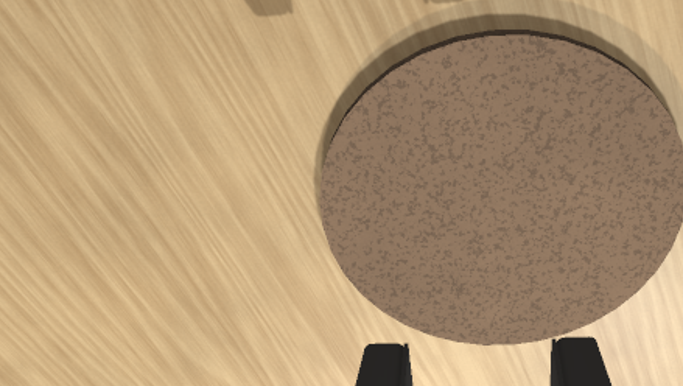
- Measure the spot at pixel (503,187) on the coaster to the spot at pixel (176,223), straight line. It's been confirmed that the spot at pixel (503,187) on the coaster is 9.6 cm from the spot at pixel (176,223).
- 9.6 cm
